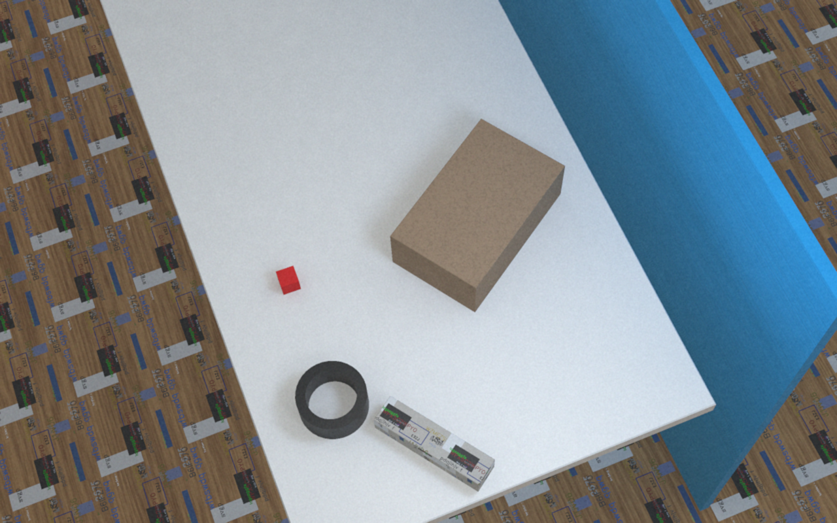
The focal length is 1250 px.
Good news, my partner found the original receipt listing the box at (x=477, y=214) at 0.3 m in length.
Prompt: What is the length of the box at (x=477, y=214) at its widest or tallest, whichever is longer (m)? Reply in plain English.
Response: You said it's 0.3 m.

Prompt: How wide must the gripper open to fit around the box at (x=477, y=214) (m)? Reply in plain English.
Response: 0.2 m

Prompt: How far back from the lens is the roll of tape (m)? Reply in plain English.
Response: Depth: 2.1 m.

